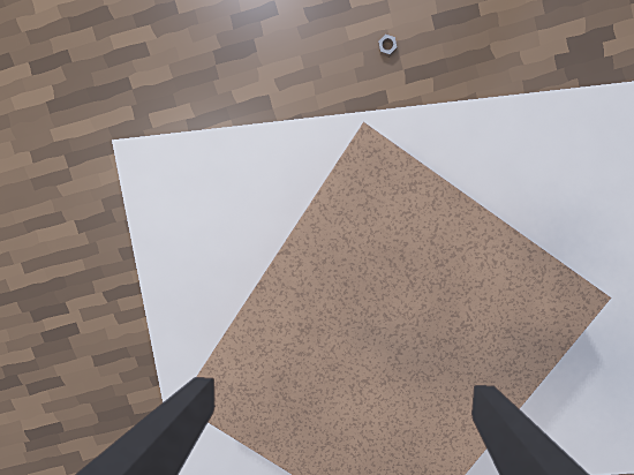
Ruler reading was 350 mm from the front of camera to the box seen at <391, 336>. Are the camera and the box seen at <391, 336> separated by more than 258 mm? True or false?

True

